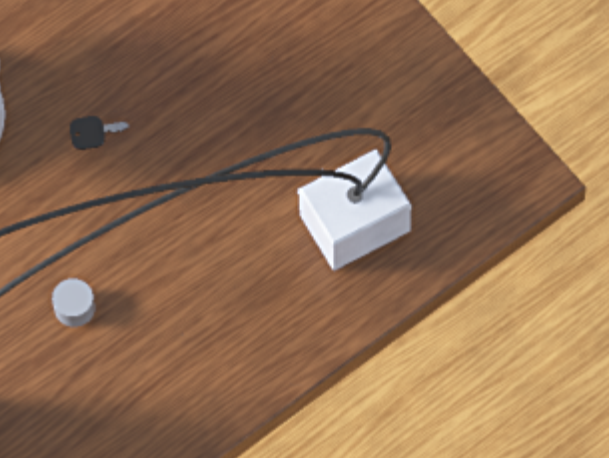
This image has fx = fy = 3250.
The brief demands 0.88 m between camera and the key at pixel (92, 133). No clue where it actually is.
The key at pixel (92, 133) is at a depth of 2.65 m.
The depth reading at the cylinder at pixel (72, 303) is 2.57 m.
